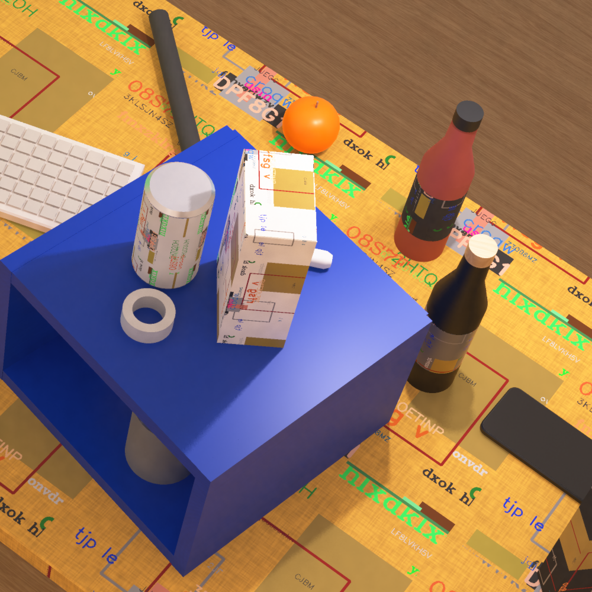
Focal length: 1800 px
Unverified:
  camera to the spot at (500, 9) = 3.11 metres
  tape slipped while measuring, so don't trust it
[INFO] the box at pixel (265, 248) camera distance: 1.6 metres
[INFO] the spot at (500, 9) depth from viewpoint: 3.52 metres
